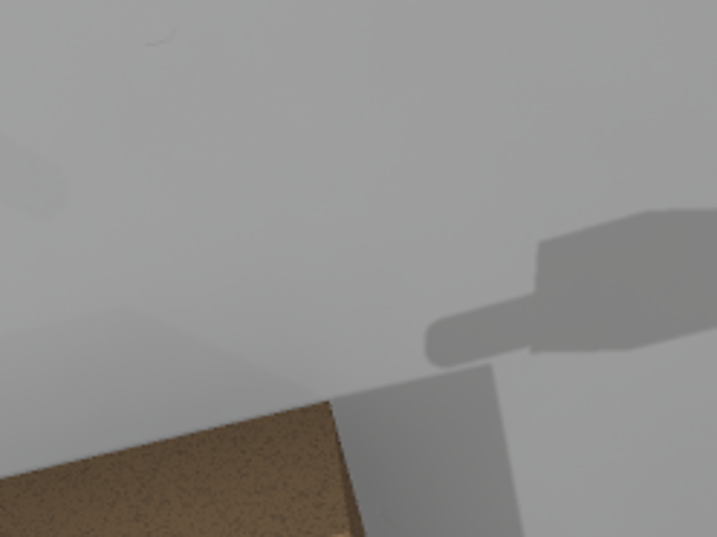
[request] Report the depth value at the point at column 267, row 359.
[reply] 20.5 cm
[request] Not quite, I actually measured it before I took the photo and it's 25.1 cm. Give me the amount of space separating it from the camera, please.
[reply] 25.1 cm
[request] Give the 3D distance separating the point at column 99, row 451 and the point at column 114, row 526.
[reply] 3.4 cm
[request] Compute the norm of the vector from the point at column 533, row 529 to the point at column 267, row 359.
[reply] 9 cm
